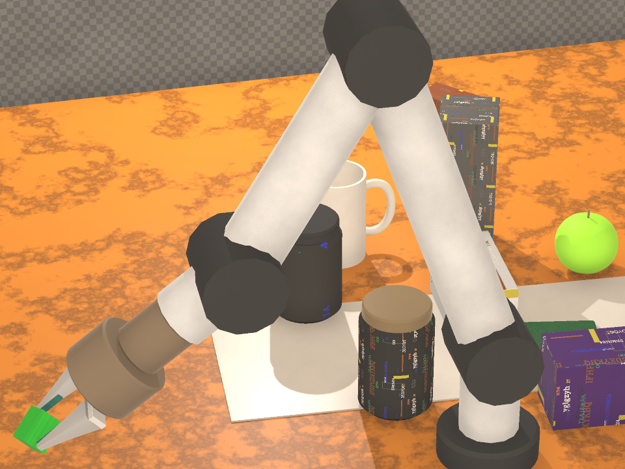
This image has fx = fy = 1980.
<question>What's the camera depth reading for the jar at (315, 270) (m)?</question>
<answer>Approx. 2.15 meters.</answer>
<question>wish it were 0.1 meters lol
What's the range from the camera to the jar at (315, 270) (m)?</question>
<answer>Approx. 2.15 meters.</answer>
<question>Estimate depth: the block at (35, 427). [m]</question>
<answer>Approx. 1.84 meters.</answer>
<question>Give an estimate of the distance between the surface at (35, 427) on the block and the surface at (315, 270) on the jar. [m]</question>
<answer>Approx. 0.43 meters.</answer>
